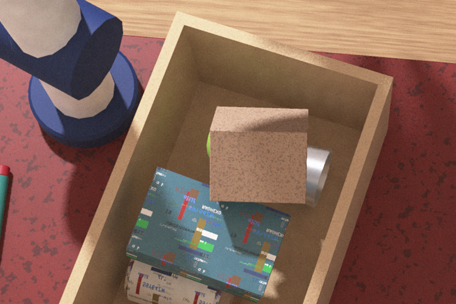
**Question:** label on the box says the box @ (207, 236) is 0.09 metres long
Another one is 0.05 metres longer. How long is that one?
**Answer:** 0.14 metres.

